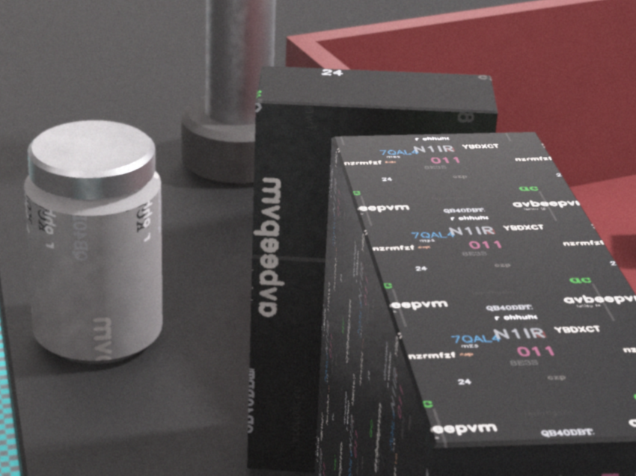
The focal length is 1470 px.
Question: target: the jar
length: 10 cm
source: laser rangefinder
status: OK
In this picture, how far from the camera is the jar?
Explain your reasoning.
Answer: Real size ≈ 10.0 cm (given)
Edge pixels: (91, 121), (96, 363)
Size in the image = √((96 − 91)² + (363 − 121)²) = 242 px
Depth = focal length × real size ÷ size in the image = 1470 × 10.0 ÷ 242 = 60.7 cm
